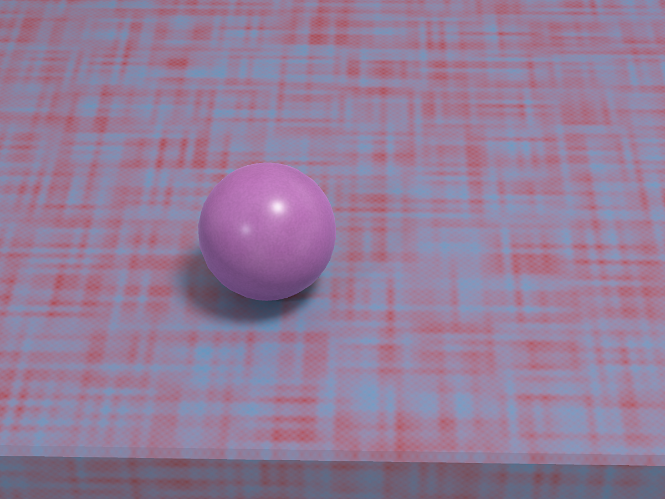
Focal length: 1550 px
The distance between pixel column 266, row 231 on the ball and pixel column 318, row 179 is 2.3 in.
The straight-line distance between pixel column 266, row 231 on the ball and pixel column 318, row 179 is 2.3 in.
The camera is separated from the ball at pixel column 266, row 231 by 13.4 in.
